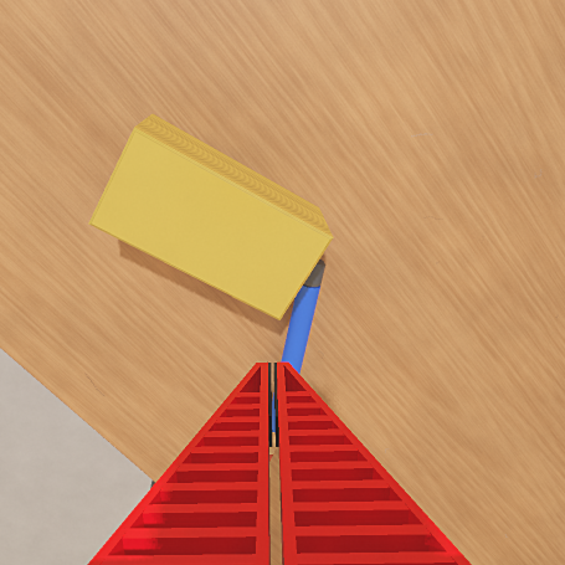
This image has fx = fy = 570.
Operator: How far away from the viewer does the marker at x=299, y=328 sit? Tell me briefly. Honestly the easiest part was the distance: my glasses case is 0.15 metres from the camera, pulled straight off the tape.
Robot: Estimated at 0.318 metres.
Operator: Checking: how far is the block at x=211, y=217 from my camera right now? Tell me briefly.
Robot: Close to 0.247 metres.
